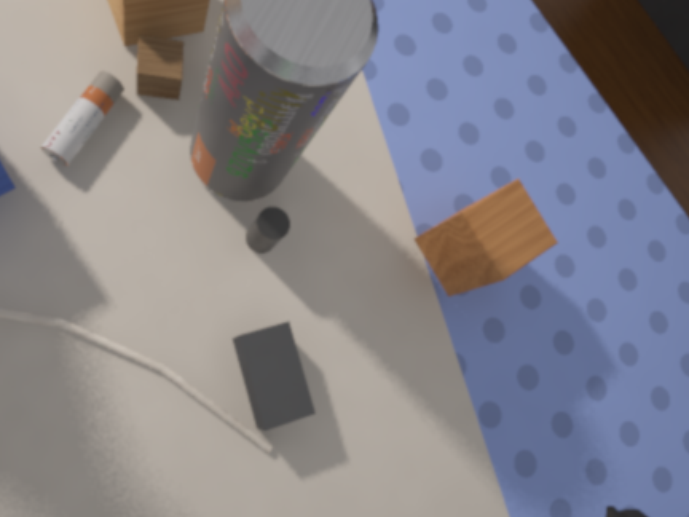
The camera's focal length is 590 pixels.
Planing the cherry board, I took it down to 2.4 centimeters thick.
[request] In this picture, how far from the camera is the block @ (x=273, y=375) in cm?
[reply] The depth is 28 centimeters.
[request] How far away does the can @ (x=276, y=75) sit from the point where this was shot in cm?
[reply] Maybe 19 centimeters.
